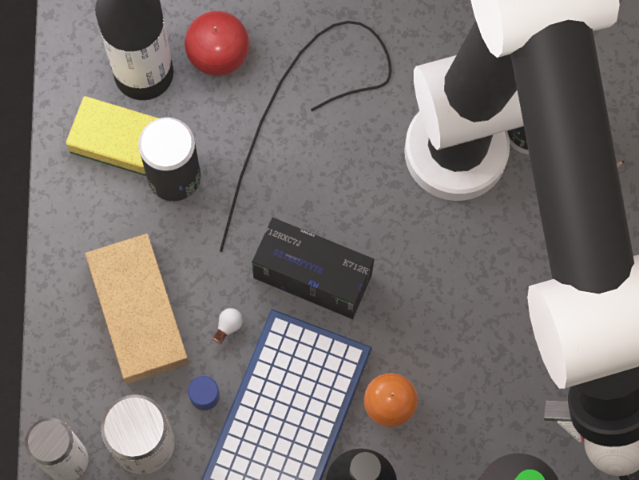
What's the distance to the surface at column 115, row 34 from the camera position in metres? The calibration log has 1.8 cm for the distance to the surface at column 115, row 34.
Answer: Roughly 1.79 m. The 1.8 cm figure must have the wrong number or unit.
